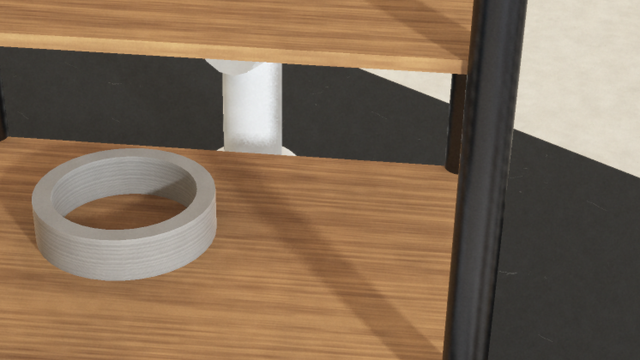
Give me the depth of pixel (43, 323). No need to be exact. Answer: 22 inches
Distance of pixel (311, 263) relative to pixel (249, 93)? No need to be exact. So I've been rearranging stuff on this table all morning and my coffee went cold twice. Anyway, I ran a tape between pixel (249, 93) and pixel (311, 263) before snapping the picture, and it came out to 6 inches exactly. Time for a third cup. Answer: 6 inches
